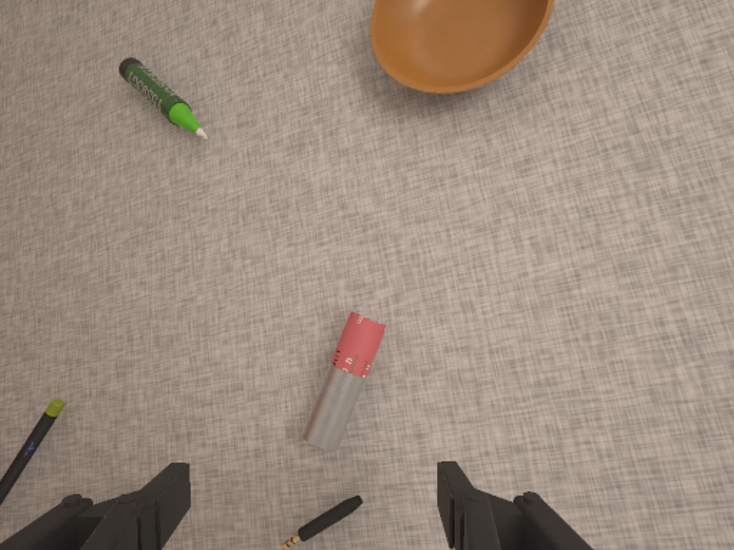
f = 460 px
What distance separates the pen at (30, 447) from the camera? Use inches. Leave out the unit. 12.3
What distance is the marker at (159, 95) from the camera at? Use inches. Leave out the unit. 12.5
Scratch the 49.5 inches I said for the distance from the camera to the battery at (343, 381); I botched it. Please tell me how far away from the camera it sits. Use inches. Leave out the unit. 9.2
